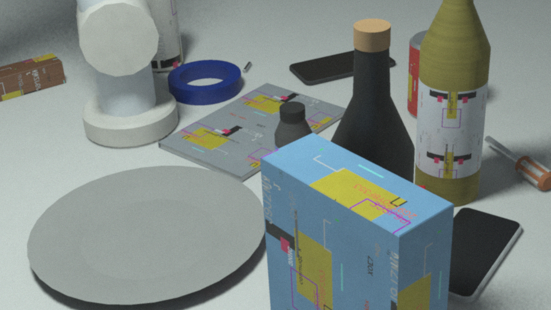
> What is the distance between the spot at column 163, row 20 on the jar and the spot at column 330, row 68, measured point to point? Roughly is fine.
27 cm.
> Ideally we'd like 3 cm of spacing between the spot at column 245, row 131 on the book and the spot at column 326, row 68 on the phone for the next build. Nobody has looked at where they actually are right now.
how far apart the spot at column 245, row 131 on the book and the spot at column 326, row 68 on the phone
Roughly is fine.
23 cm.
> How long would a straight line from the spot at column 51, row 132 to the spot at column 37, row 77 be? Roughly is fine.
15 cm.
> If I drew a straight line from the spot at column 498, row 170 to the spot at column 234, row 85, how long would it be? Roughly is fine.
42 cm.
